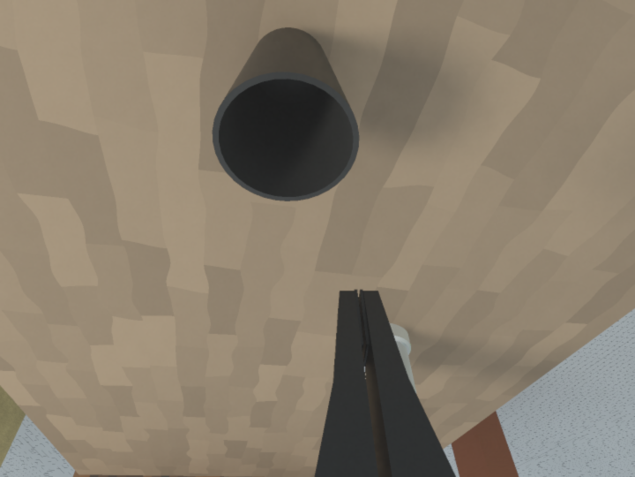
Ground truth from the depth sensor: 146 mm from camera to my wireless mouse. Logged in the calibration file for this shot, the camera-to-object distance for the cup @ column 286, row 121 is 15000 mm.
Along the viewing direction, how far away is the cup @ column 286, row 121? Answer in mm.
That 15000 mm doesn't fit this picture. I'd estimate 255 mm.
